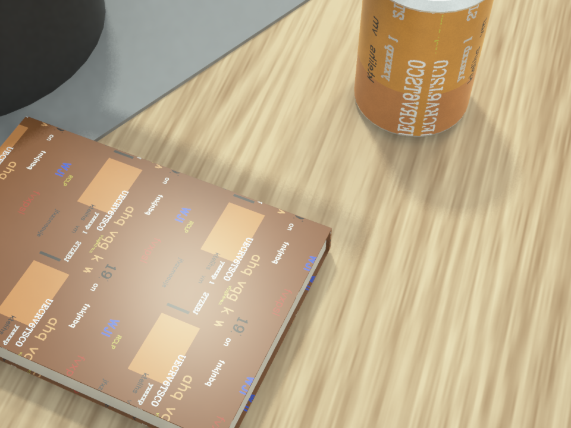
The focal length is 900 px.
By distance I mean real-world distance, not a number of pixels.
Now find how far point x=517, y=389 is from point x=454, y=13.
approx. 20.1cm
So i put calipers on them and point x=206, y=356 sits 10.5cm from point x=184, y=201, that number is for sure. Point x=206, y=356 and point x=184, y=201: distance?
10.5cm
